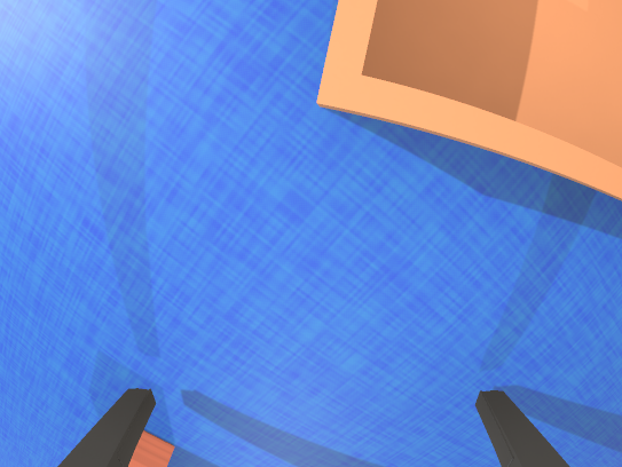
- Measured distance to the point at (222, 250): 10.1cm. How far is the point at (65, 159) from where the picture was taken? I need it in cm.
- 9.4cm
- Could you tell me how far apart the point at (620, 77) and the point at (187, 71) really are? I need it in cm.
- 12.4cm
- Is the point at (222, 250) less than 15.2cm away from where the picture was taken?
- yes
